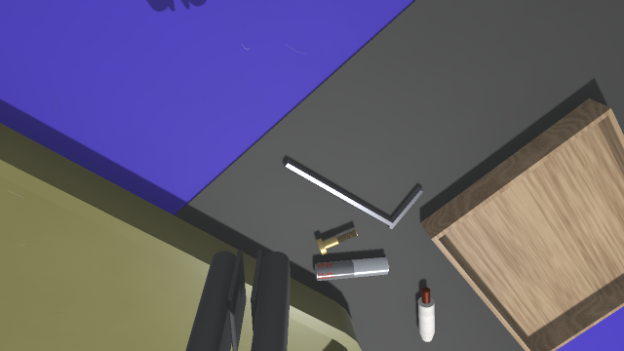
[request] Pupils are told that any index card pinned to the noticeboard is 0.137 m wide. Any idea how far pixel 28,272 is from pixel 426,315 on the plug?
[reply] Taking depth into account, pixel 426,315 on the plug and pixel 28,272 are 0.237 m apart.
